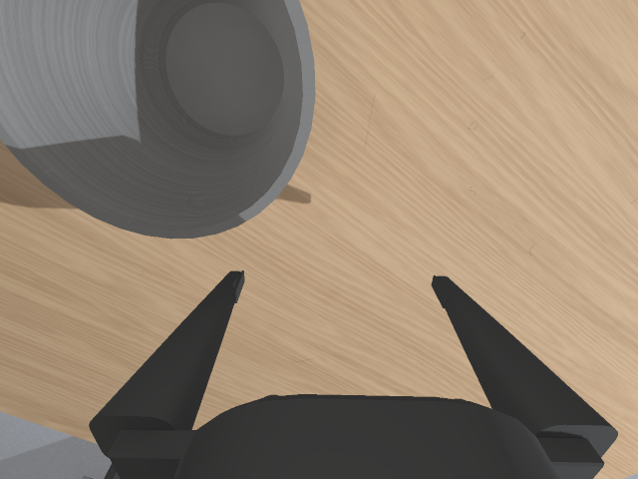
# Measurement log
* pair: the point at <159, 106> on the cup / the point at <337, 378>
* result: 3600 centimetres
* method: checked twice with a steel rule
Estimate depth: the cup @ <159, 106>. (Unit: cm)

Its depth is about 13.3 centimetres.

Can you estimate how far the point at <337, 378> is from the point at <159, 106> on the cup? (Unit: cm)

Roughly 21.7 centimetres. The 3600 centimetres figure must have the wrong number or unit.

